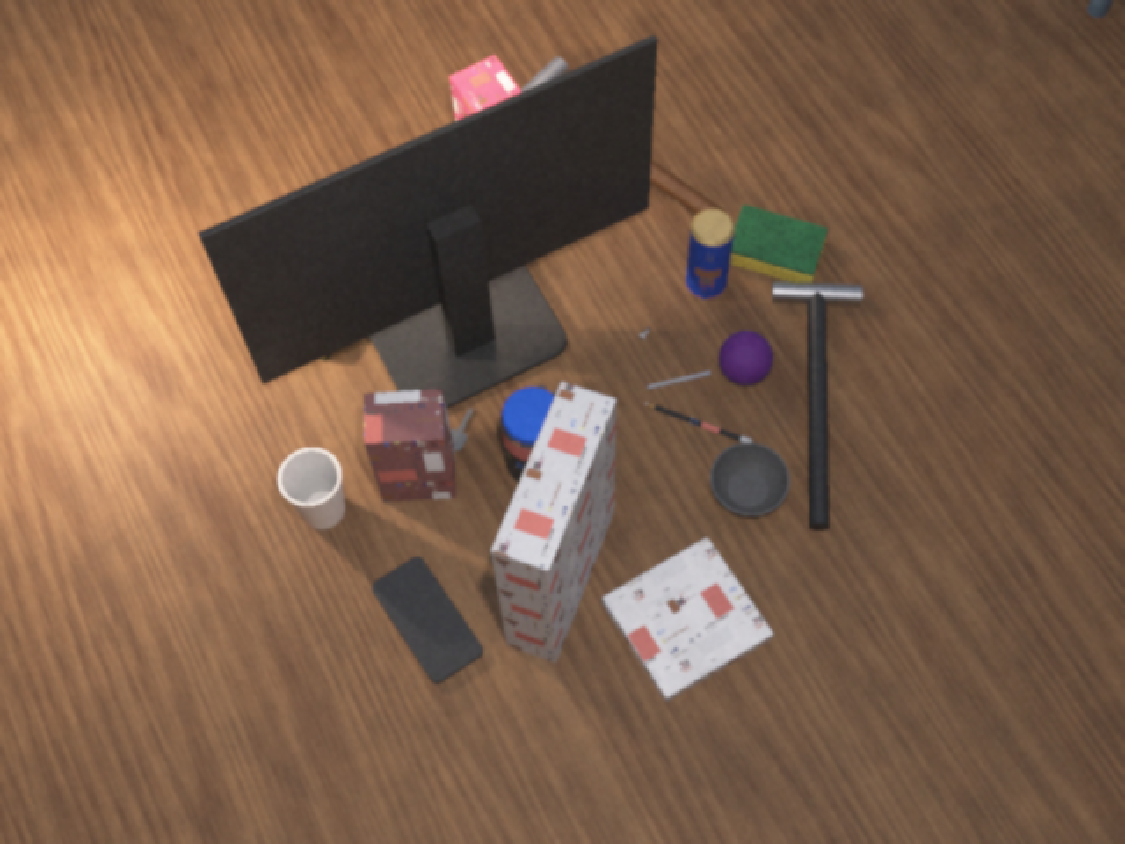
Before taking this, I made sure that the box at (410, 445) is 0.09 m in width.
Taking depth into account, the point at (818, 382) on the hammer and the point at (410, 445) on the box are 0.48 m apart.
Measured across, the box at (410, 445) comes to 0.09 m.
